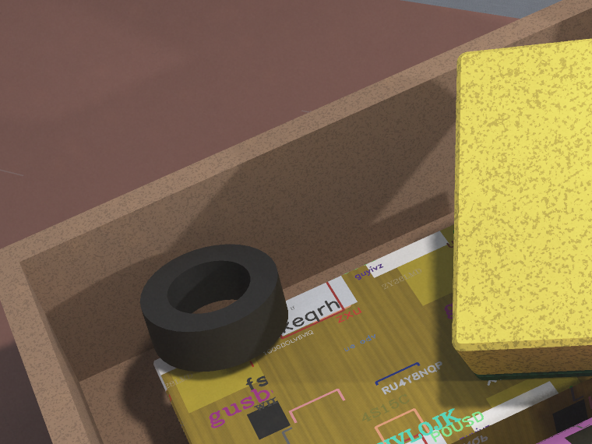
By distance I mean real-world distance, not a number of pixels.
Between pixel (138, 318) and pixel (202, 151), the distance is 13 centimetres.
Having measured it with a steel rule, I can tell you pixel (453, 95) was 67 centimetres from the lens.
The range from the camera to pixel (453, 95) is 67 centimetres.
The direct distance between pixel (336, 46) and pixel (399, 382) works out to 26 centimetres.
